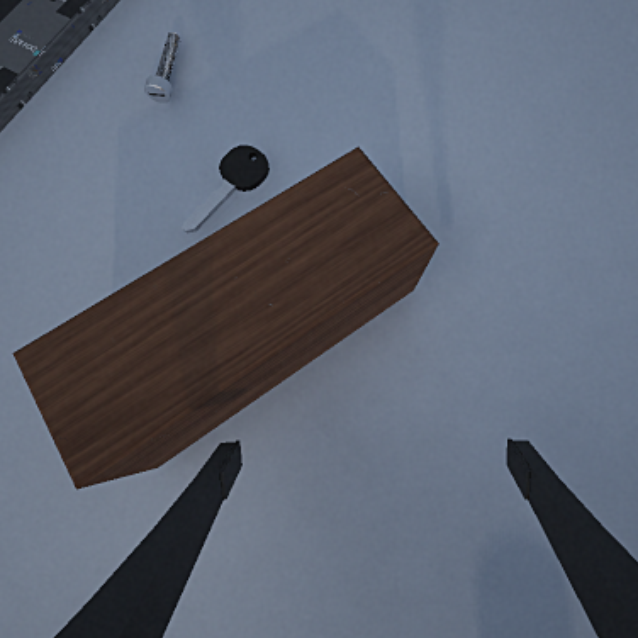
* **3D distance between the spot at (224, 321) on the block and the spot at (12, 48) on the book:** 190 millimeters.
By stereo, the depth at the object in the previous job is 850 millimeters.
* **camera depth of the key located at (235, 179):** 182 millimeters.
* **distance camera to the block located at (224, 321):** 119 millimeters.
